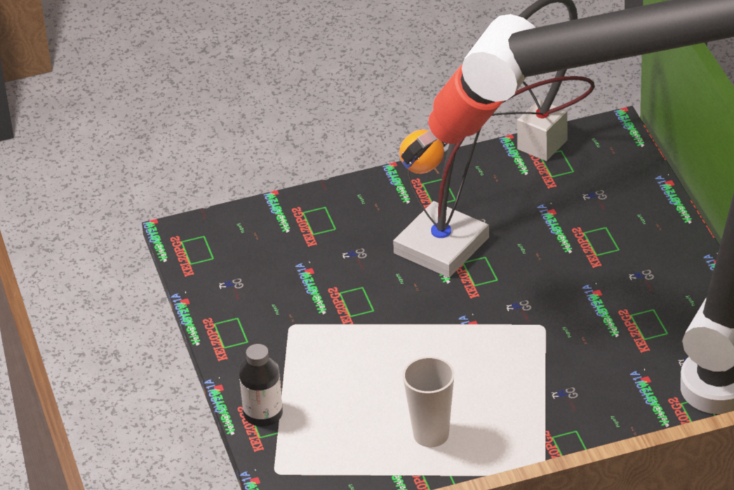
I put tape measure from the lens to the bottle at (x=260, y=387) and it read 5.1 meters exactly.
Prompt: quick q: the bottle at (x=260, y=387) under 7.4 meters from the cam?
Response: yep

